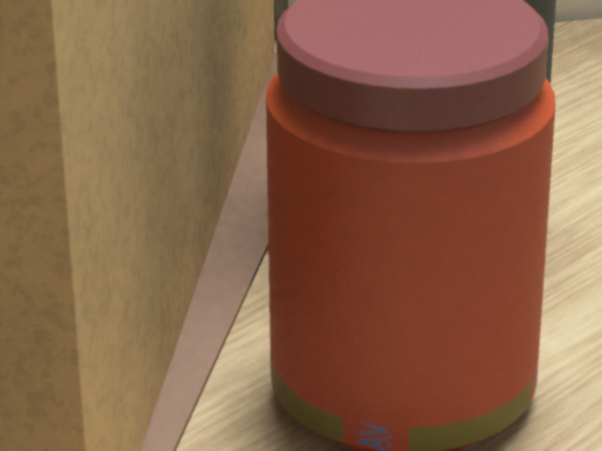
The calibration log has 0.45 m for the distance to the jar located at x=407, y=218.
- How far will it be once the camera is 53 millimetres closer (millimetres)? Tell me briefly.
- Going by the figure you gave, it's 397 millimetres.
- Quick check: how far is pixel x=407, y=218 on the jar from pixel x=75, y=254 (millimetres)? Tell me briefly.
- Straight line: 84 millimetres.
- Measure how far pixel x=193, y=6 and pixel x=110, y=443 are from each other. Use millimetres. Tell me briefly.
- It comes to 135 millimetres.
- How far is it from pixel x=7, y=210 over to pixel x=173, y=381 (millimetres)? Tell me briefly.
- I get 130 millimetres.
